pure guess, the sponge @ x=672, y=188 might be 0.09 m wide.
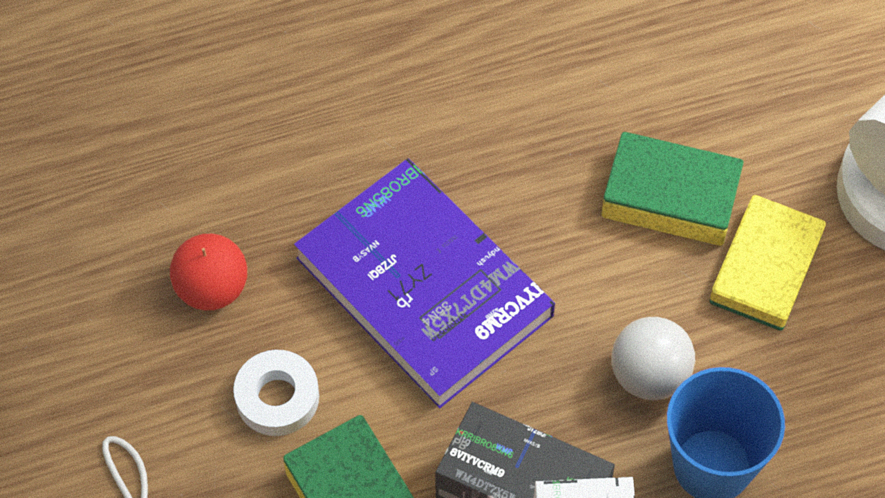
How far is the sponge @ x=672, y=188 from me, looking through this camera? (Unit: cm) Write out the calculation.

Actual span ≈ 10.5 cm
Opposite edges: (610, 173), (733, 202)
Span in the image = √((733 − 610)² + (202 − 173)²) = 126 px
Focal length ≈ 2060 px
Distance = focal length × actual span / span in the image = 2060 × 10.5 / 126 = 171.7 cm
